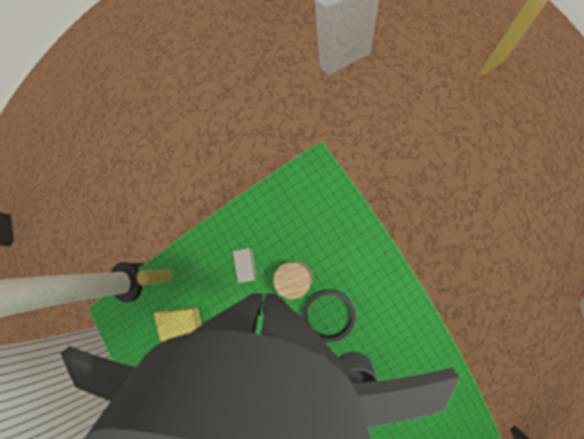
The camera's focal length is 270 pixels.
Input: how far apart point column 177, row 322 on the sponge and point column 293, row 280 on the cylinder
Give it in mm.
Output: 244 millimeters
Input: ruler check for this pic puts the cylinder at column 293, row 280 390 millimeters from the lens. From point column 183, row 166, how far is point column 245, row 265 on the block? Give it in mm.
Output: 1274 millimeters
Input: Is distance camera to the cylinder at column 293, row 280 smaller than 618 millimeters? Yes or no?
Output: yes
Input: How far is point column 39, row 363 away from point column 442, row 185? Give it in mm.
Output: 1887 millimeters
